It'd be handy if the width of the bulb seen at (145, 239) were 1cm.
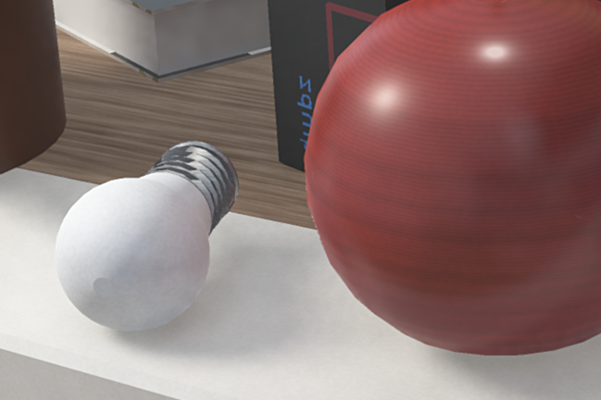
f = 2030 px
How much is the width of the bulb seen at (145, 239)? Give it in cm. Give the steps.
Depth ≈ 35.6 cm
Edge pixels: (75, 204), (210, 255)
Span in the image = sqrt((210 - 75)^2 + (255 - 204)^2) = 144 px
Real span = depth * span in the image / focal length = 35.6 * 144 / 2030 = 2.5 cm
